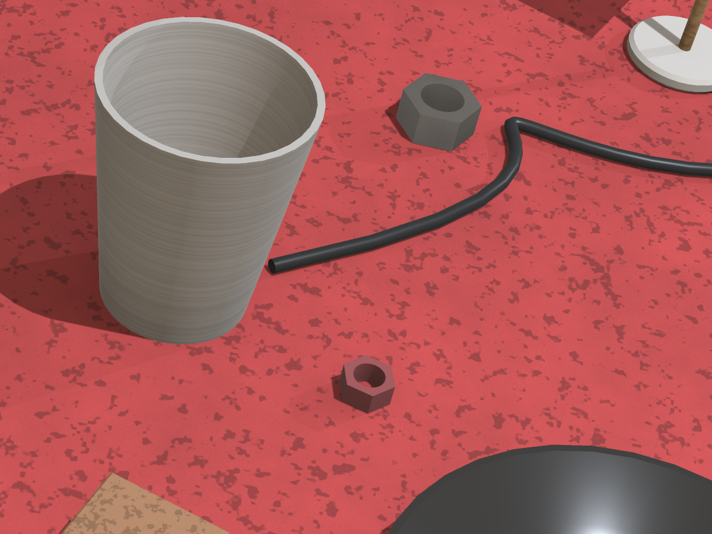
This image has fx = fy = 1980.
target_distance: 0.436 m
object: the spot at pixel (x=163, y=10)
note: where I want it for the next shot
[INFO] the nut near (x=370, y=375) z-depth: 0.783 m
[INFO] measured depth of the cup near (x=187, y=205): 0.719 m
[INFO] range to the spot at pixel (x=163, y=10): 0.94 m
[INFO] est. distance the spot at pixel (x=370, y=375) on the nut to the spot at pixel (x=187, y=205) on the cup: 0.113 m
